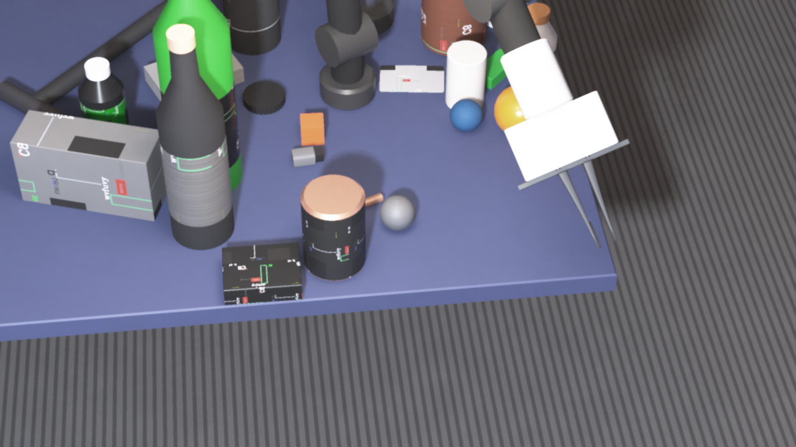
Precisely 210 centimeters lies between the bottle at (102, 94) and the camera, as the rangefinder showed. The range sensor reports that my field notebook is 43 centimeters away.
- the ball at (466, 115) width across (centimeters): 5
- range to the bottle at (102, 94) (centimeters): 210
